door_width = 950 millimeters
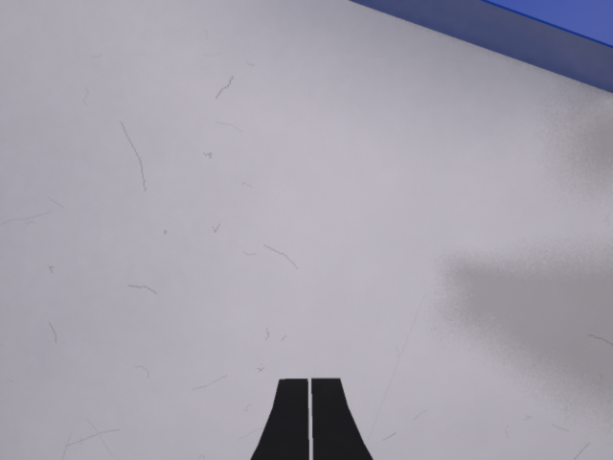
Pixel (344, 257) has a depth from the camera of 234 millimeters.
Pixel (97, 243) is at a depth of 232 millimeters.
